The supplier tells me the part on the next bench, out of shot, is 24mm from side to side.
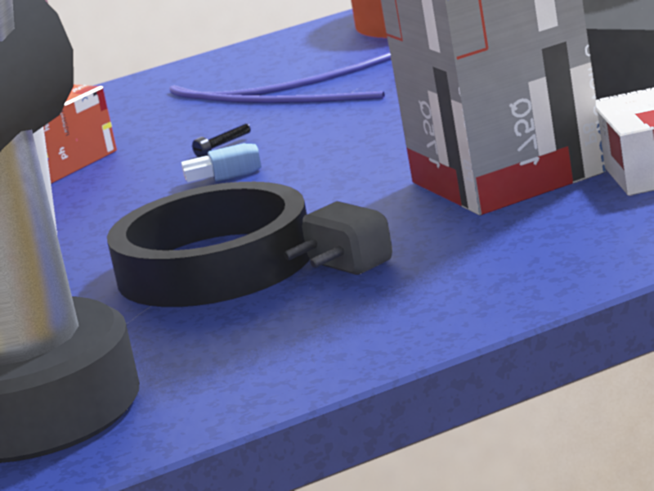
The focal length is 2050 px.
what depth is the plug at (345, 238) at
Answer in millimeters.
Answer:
Approx. 915mm.
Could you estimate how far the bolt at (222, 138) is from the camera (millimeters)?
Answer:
Approx. 1126mm.
